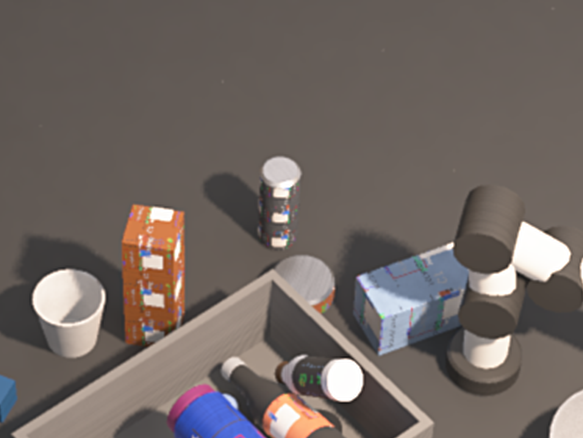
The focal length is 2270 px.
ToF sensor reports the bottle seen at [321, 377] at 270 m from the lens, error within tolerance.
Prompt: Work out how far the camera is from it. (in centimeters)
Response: About 270 cm, going by the photo. Is 270 m a typo?

